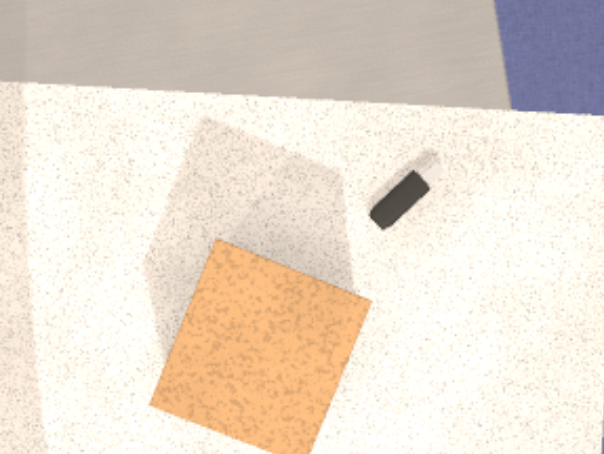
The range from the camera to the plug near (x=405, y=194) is 525 mm.
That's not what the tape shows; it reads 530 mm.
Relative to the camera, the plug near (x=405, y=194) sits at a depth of 530 mm.
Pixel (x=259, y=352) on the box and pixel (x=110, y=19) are 251 mm apart.
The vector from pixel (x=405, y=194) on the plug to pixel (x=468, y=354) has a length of 119 mm.
